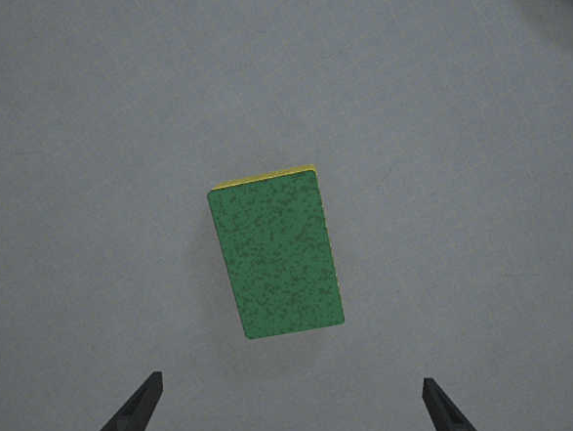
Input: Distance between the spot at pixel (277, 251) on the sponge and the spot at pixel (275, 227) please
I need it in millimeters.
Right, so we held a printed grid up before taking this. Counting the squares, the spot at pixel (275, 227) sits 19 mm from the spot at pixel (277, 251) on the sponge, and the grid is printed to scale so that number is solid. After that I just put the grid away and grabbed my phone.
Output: 19 mm
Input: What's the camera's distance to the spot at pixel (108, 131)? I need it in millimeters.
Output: About 323 mm
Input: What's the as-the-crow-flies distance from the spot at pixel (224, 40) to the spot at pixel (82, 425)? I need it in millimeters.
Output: About 384 mm
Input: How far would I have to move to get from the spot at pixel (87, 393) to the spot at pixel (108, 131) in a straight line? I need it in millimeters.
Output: About 252 mm
